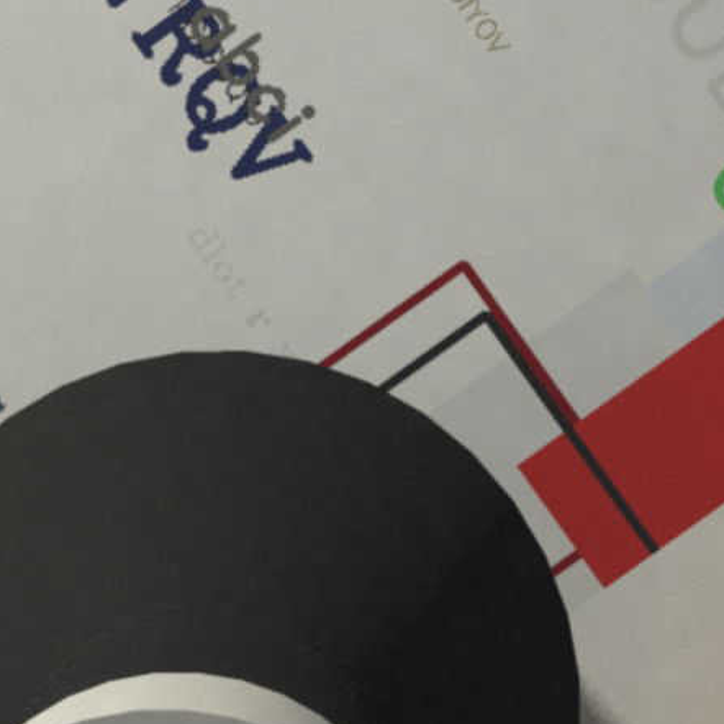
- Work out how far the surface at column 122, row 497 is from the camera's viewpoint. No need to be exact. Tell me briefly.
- I'd estimate 8 inches.
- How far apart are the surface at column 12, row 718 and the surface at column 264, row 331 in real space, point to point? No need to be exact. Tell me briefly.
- Just about 9 inches.
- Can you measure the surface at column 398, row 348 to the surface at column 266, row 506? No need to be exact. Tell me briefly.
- It comes to 9 inches.
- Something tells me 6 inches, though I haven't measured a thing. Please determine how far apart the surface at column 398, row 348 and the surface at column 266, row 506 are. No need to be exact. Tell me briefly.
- approx 9 inches
